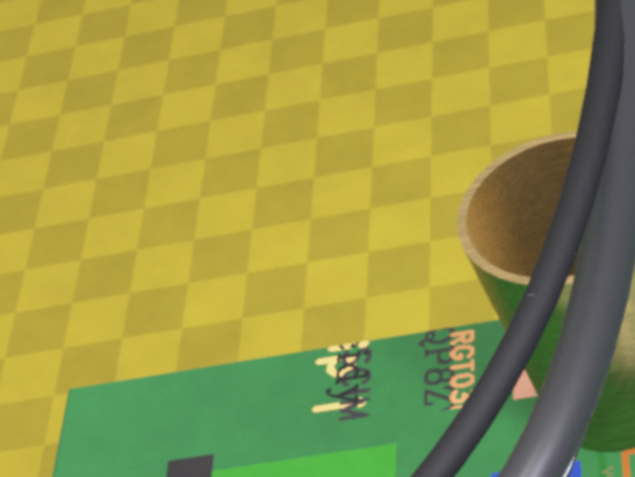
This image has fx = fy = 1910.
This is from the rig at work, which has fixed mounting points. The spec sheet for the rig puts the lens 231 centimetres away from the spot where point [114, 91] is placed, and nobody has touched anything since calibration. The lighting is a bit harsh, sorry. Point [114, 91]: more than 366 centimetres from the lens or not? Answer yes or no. No.
